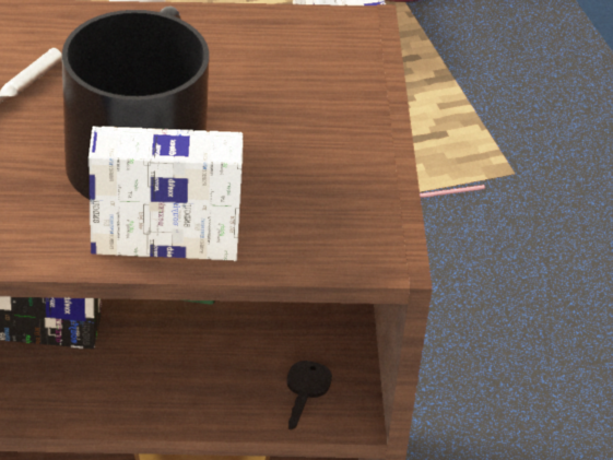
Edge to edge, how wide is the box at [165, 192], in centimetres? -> about 8.2 cm
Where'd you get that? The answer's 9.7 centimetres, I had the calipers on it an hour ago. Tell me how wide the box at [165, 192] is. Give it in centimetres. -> 9.7 cm
